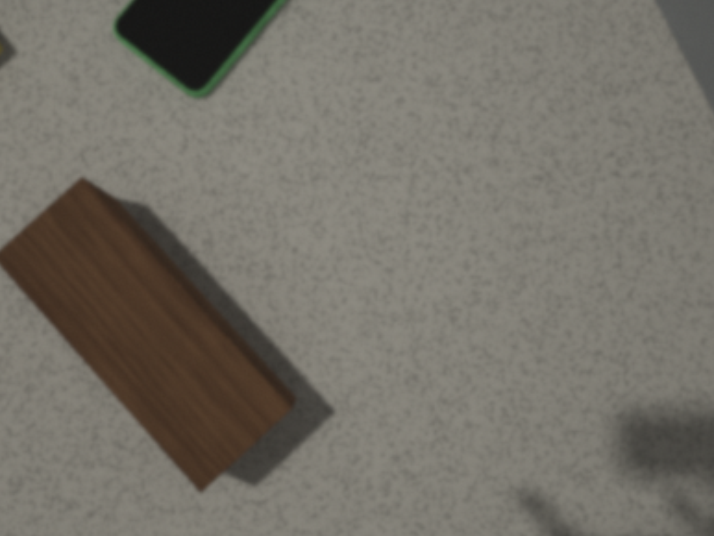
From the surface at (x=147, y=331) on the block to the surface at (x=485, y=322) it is 19.7 cm.
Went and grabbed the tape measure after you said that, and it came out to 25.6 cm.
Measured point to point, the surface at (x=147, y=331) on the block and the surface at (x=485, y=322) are 25.6 cm apart.
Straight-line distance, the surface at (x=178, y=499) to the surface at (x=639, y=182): 43.4 cm.
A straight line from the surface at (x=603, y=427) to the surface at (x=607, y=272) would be 11.9 cm long.
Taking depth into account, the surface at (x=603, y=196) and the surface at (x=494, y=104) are 11.2 cm apart.
